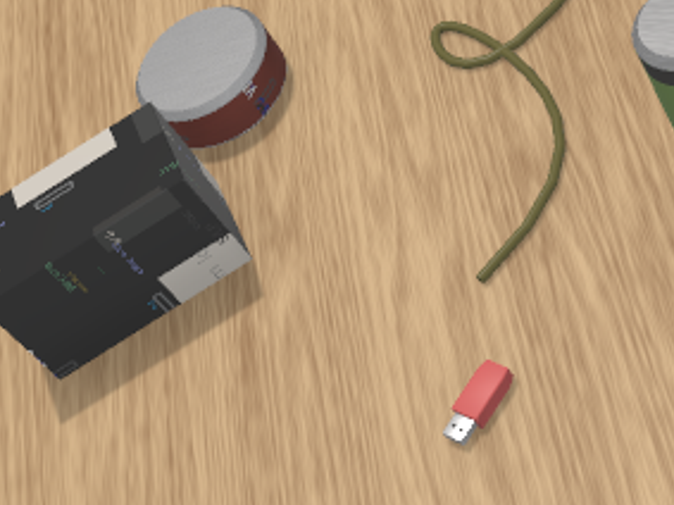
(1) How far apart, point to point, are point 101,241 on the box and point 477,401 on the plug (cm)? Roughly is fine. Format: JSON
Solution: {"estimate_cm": 22}
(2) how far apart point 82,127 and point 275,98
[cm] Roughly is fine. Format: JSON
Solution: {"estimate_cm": 14}
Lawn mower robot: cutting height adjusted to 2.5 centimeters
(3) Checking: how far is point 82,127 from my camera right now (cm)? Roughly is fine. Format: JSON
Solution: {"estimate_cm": 111}
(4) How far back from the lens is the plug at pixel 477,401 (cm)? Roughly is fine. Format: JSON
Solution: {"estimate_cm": 85}
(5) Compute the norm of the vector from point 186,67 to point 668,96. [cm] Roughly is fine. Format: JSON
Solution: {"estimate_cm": 36}
